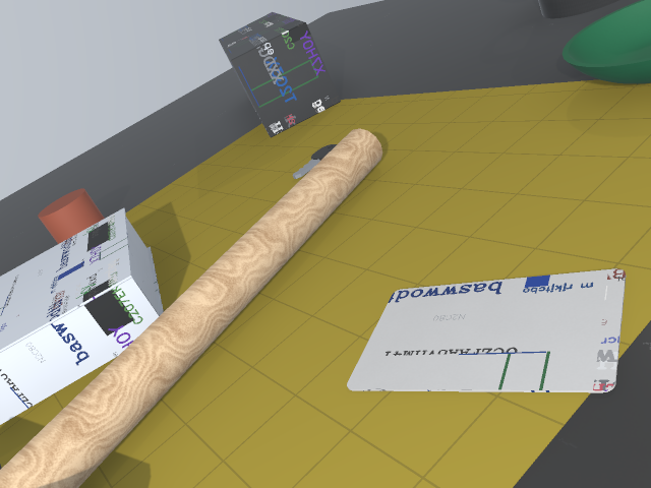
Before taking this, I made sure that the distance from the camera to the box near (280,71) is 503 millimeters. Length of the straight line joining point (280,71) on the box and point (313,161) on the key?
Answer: 124 millimeters
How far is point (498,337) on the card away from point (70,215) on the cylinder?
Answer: 378 millimeters
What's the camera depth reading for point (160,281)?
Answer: 363 millimeters
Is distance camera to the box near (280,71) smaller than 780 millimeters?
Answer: Yes
